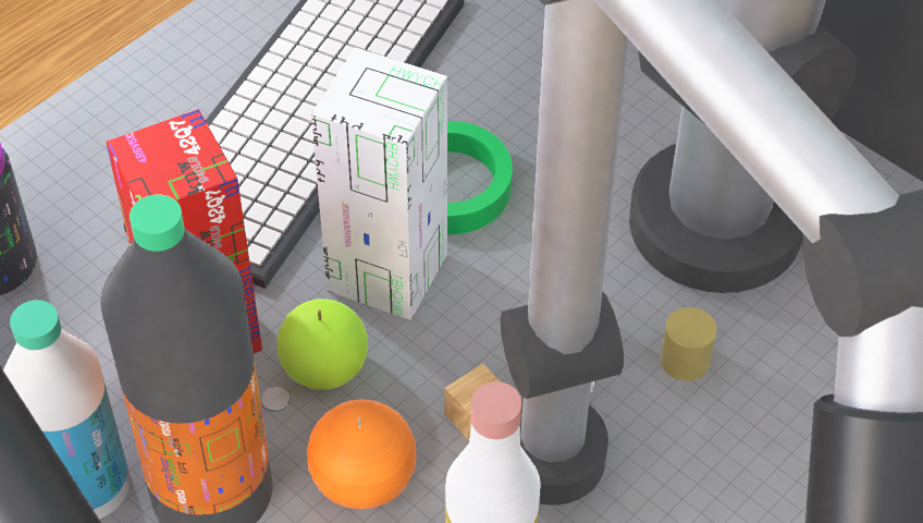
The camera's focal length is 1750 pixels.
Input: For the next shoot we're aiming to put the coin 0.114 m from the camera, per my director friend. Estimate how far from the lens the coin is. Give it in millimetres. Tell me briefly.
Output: Roughly 1313mm.
